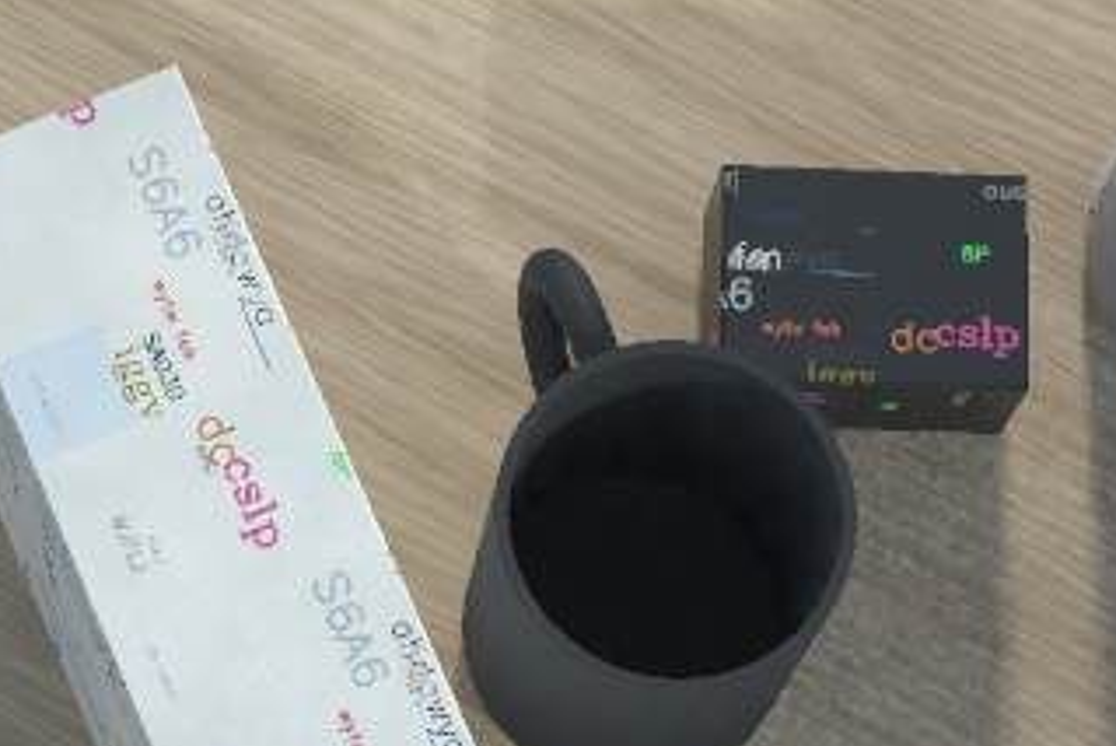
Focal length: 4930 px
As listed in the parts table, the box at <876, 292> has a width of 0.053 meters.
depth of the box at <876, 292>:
0.817 meters
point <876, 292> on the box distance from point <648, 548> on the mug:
0.059 meters
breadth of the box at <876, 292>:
0.053 meters
